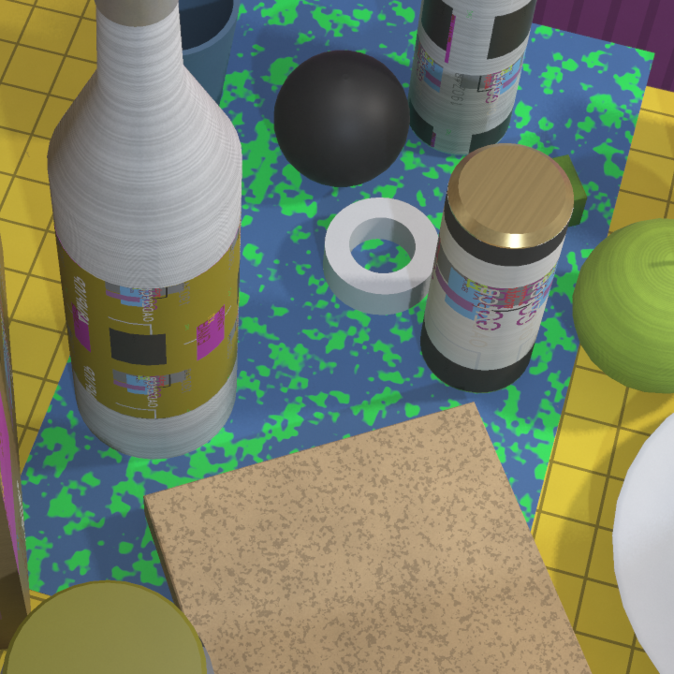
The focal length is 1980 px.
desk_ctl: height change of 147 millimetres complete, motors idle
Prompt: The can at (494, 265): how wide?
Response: 51 millimetres.

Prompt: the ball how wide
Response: 65 millimetres.

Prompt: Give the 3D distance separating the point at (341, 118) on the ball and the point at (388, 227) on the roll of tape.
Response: 62 millimetres.

